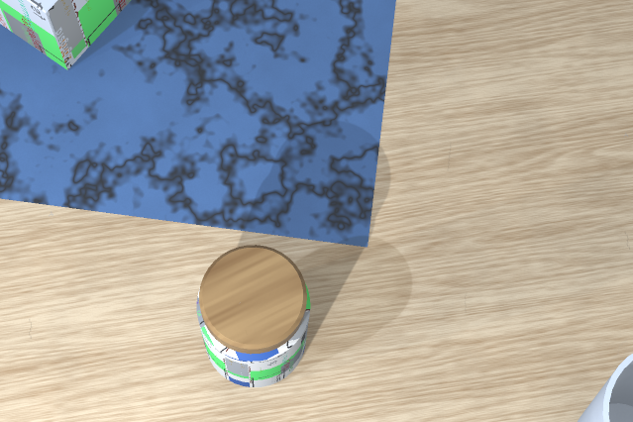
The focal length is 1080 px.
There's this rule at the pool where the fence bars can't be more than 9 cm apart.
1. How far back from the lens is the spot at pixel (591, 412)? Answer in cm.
~57 cm
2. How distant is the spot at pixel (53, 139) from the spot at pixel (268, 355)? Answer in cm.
~22.2 cm
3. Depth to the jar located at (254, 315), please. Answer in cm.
~54.6 cm
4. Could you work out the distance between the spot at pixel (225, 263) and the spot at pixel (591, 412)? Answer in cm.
~20.9 cm
